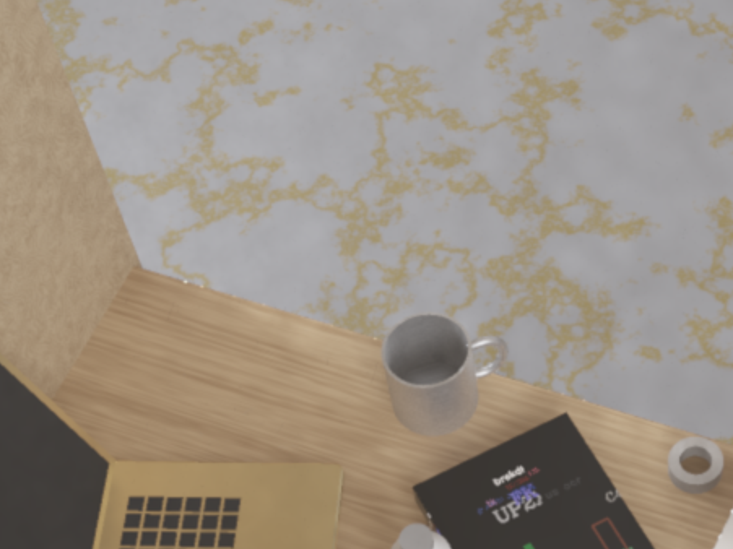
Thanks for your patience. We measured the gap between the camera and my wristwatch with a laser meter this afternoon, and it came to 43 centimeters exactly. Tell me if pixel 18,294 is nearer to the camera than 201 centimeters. yes
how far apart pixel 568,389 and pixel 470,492 roughly 86 centimeters
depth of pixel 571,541 roughly 165 centimeters
